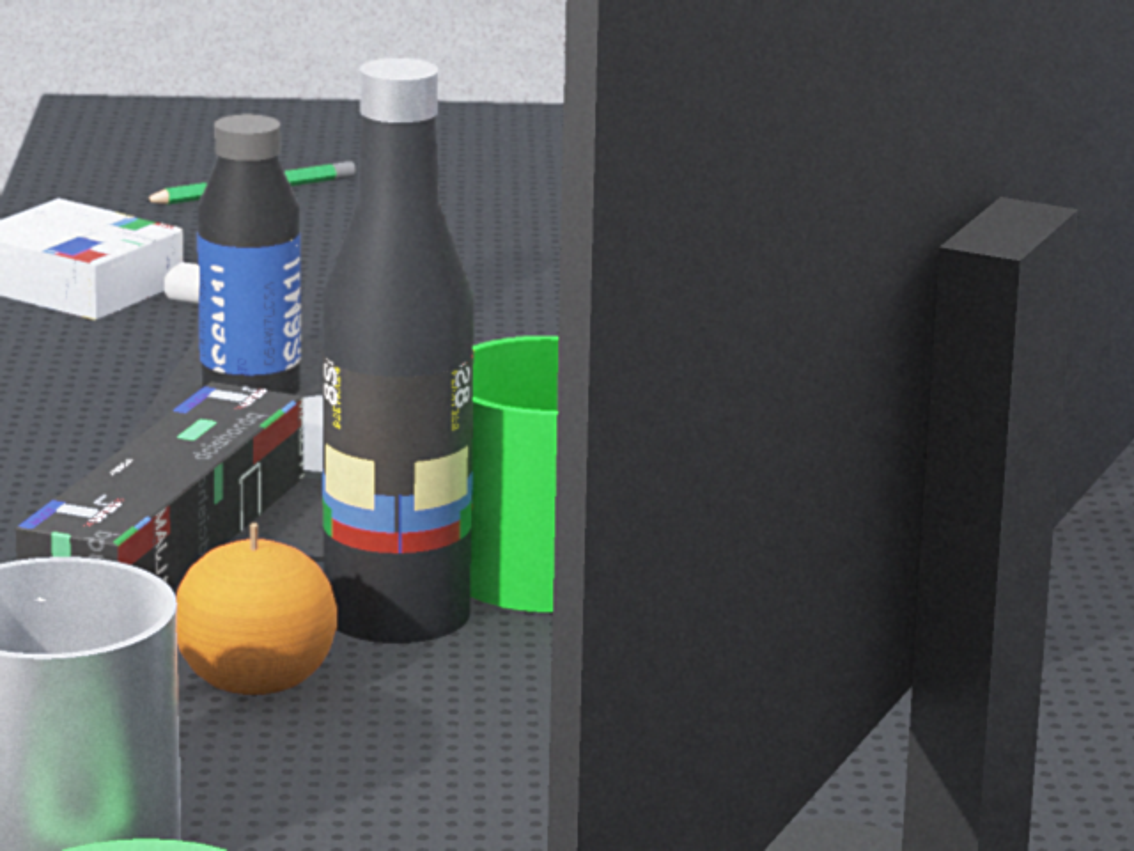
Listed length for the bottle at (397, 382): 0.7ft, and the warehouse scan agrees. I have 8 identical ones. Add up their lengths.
5.6ft
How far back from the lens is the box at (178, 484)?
4.3ft
